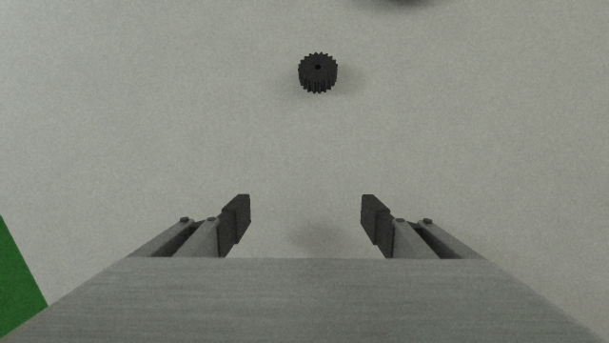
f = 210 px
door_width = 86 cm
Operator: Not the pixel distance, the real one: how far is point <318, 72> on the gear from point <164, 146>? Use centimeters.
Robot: approx. 18.4 cm
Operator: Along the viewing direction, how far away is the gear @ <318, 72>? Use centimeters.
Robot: approx. 22.7 cm
